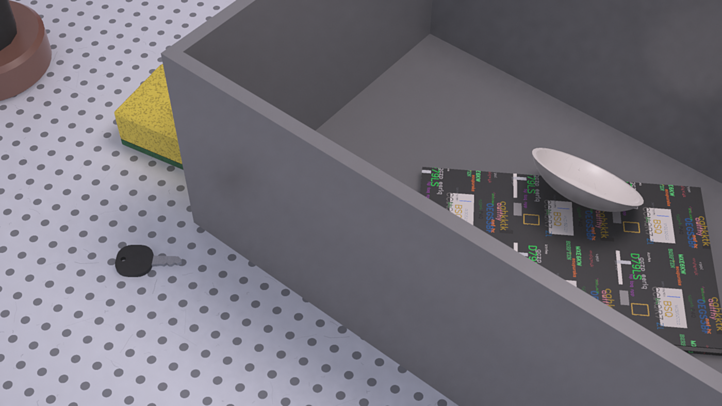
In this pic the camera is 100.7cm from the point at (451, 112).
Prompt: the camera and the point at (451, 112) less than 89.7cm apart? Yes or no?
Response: No

